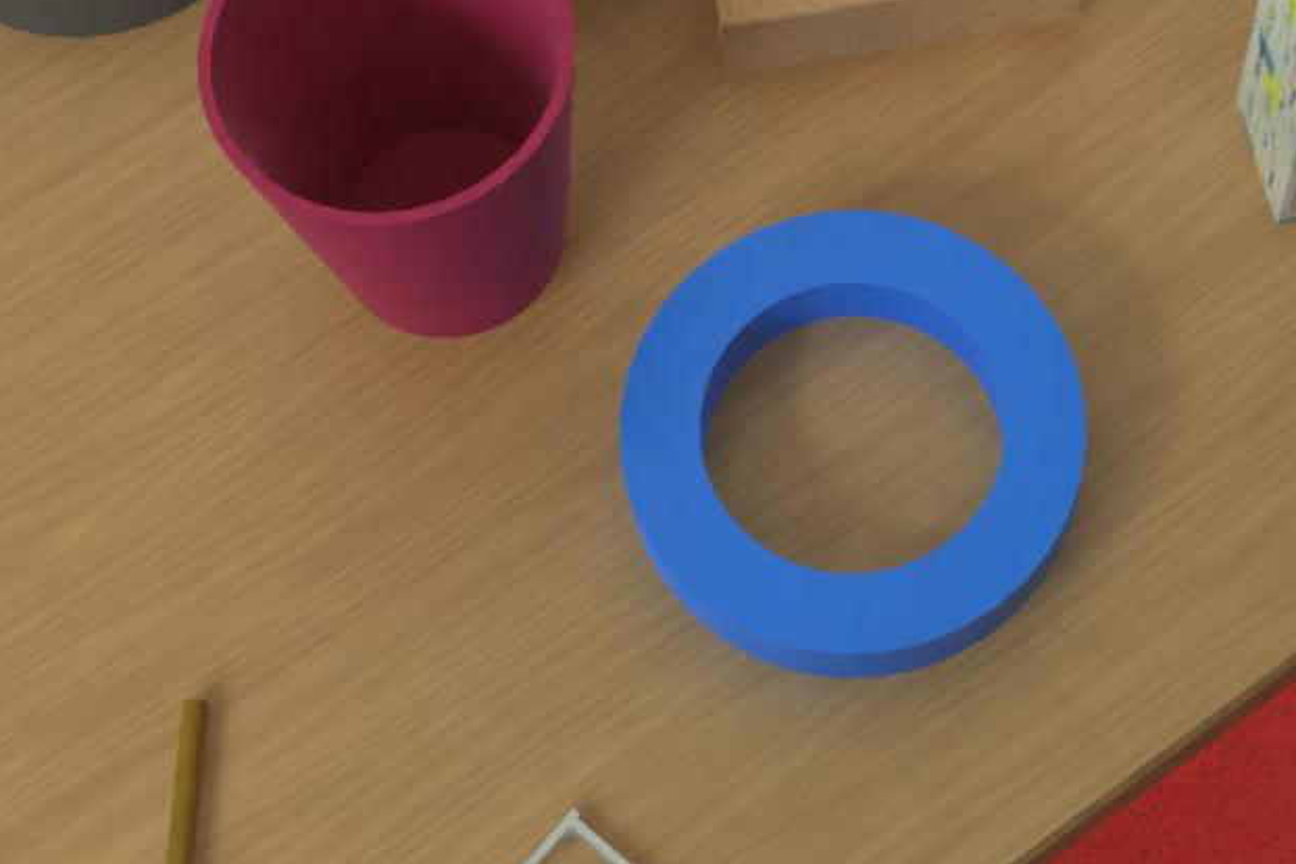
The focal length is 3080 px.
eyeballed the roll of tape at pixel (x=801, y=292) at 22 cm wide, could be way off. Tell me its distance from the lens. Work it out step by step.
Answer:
Real span ≈ 11.5 cm
Edges: (619, 444), (1084, 444)
Span in the image = 1084 − 619 = 465 px
Depth = focal length × real span ÷ span in the image = 3080 × 11.5 ÷ 465 = 76.2 cm
